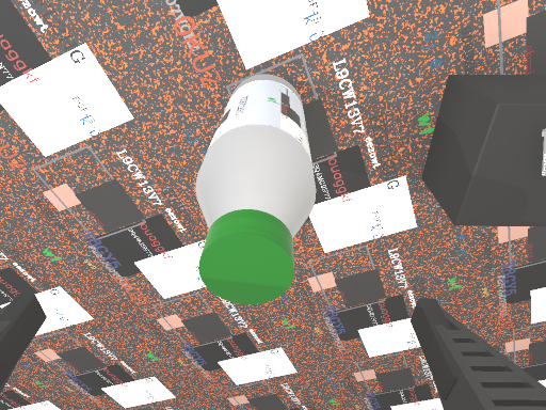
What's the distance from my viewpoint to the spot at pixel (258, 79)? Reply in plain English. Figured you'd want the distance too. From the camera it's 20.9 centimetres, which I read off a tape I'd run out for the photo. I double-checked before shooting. Depth: 20.9 centimetres.
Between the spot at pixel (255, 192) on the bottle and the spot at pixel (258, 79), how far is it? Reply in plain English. Straight line: 11.6 centimetres.
